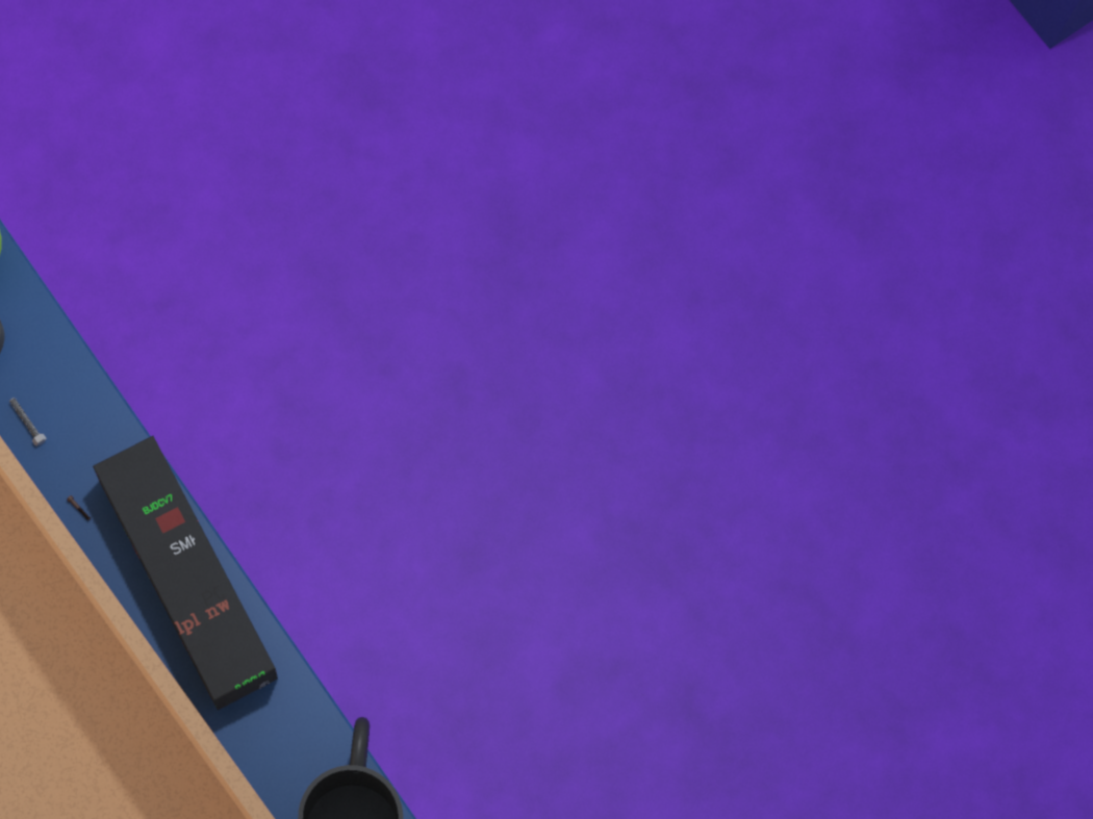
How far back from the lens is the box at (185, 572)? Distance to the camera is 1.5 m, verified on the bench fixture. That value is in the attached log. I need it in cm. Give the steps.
Distance ≈ 150.0 cm (as stated)
There's nothing to calculate: the depth is 150.0 cm.
